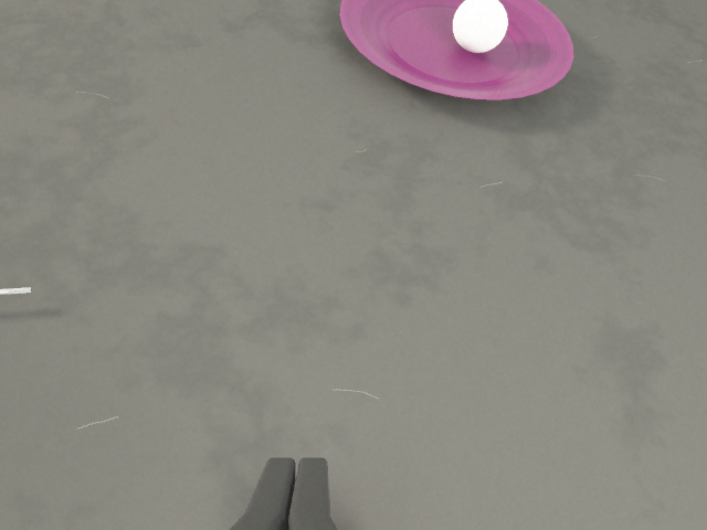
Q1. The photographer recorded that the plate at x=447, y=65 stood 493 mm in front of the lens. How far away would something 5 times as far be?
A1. 2465 mm

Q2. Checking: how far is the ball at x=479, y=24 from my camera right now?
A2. around 476 mm

